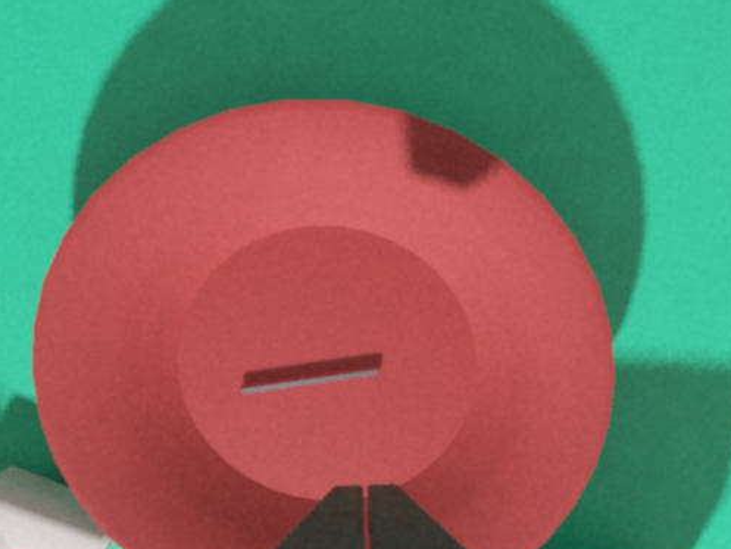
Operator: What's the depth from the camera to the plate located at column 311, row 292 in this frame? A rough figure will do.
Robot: Looks like 8in.
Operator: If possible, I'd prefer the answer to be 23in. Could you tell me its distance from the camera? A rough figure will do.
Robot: It's about 8in away.
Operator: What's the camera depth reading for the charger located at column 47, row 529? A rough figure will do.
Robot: The camera is 8in from the charger located at column 47, row 529.
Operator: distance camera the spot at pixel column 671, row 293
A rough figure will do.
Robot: Its depth is about 8in.
